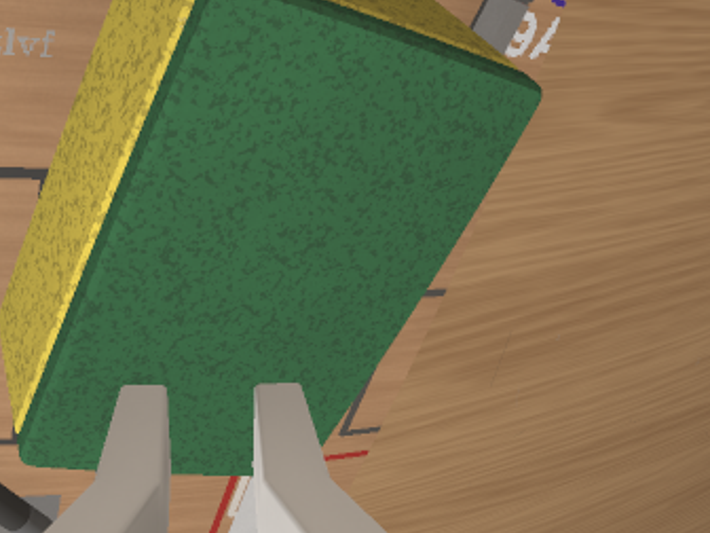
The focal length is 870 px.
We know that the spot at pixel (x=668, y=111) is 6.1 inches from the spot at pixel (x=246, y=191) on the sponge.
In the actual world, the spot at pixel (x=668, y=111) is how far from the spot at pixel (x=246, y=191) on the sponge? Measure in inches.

6.1 inches.

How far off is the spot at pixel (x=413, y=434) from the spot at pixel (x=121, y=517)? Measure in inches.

About 7.5 inches.

